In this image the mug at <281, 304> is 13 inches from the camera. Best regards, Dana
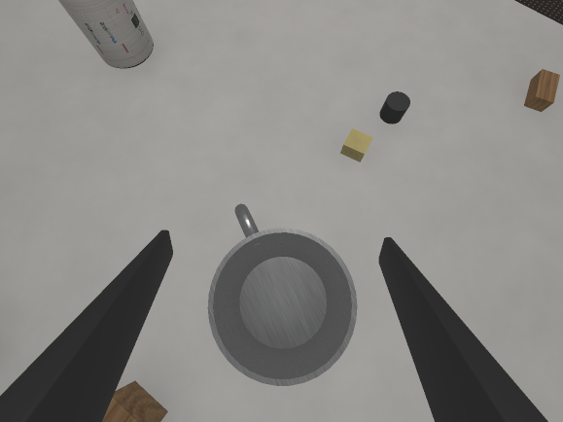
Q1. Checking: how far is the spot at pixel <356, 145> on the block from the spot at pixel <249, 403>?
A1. 13 inches

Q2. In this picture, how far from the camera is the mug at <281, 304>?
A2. 13 inches

